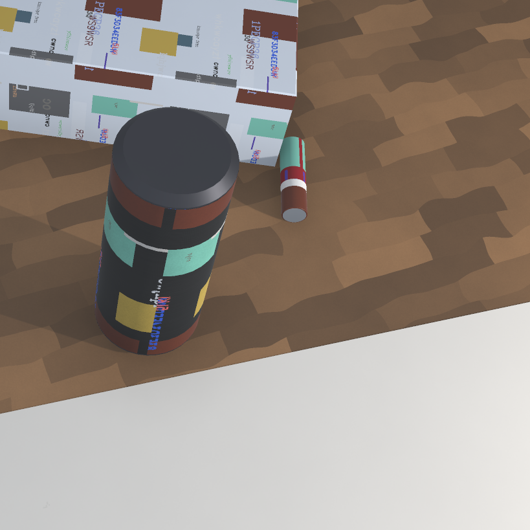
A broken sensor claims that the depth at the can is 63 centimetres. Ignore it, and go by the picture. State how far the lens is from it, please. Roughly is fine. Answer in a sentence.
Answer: The camera sees the can at a depth of 47 centimetres.
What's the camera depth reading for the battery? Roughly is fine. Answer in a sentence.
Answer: Seen from the camera, the battery lies at a depth of 62 centimetres.
